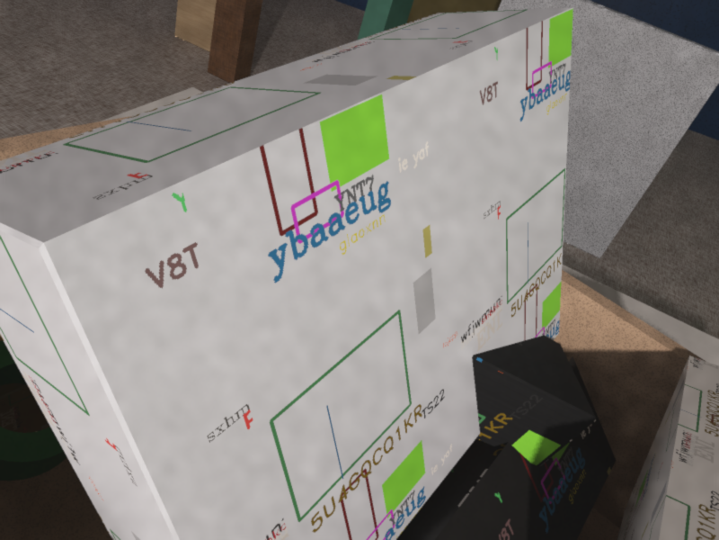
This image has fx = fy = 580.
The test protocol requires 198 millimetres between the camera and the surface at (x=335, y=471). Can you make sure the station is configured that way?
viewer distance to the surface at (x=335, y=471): 163 millimetres
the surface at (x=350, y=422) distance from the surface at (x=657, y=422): 215 millimetres
